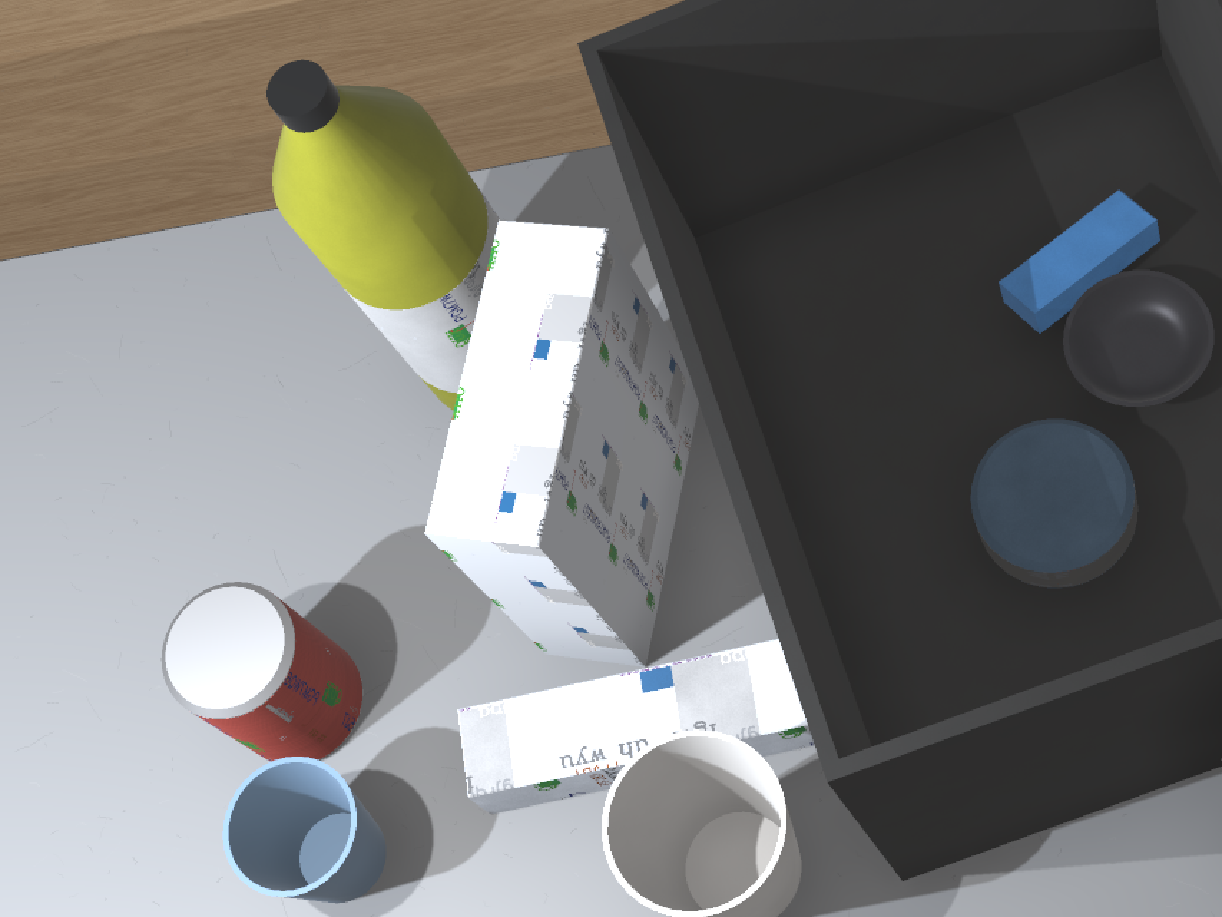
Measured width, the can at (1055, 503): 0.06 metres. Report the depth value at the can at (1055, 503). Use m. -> The camera is separated from the can at (1055, 503) by 0.93 metres.
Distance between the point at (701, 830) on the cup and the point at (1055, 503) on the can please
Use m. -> Taking depth into account, the point at (701, 830) on the cup and the point at (1055, 503) on the can are 0.18 metres apart.
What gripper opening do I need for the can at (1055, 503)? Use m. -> The physical width of the can at (1055, 503) comes out to 0.06 metres.
